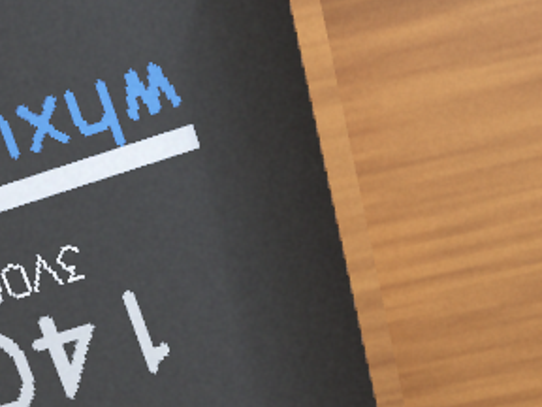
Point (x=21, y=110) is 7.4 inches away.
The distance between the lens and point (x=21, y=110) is 7.4 inches.
